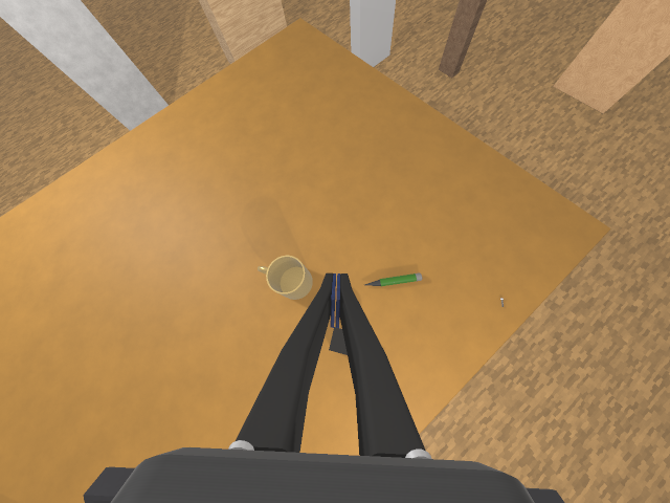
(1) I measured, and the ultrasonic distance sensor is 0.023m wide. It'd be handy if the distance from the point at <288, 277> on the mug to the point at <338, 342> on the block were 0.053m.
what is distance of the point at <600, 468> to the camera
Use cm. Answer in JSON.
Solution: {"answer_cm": 92.3}
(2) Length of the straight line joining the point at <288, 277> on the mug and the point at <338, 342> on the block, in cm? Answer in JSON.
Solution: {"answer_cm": 18.9}
